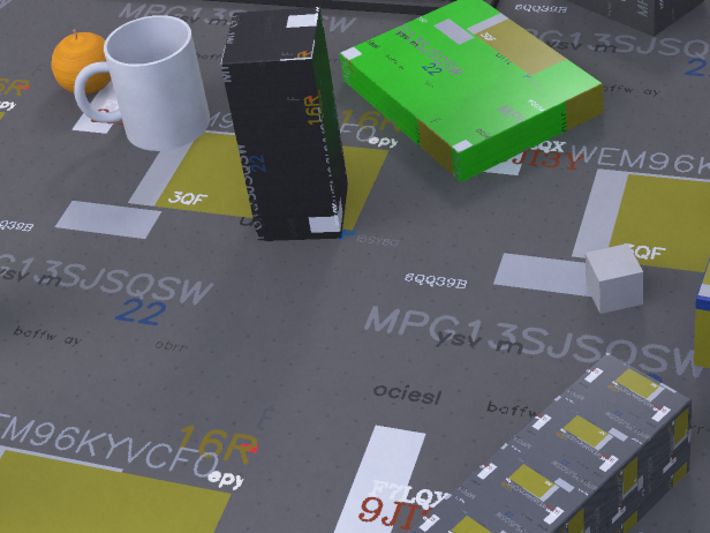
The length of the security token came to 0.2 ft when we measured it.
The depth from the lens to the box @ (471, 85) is 4.4 ft.
